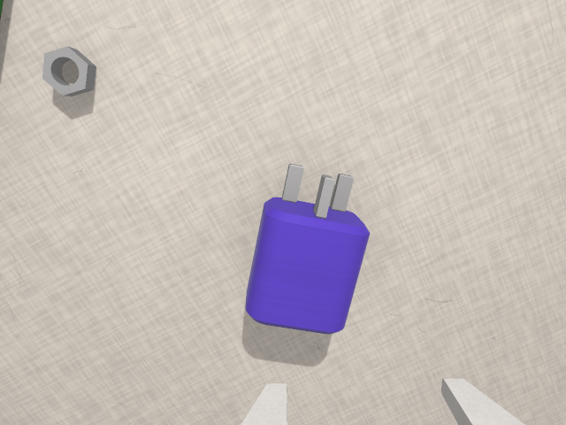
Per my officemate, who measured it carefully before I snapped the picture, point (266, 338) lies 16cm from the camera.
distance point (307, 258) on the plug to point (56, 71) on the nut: 10cm
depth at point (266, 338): 16cm
